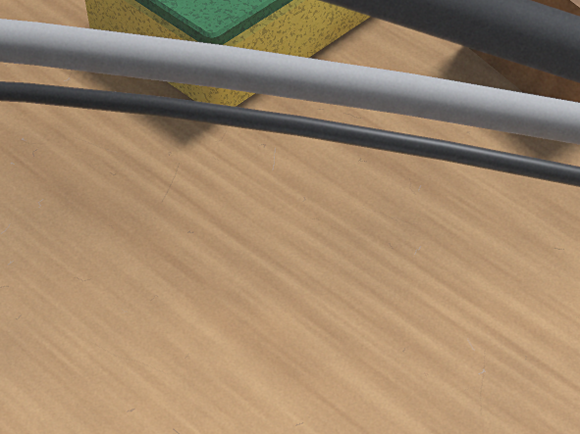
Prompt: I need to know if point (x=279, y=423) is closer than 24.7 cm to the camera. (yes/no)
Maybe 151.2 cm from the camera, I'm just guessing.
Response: No

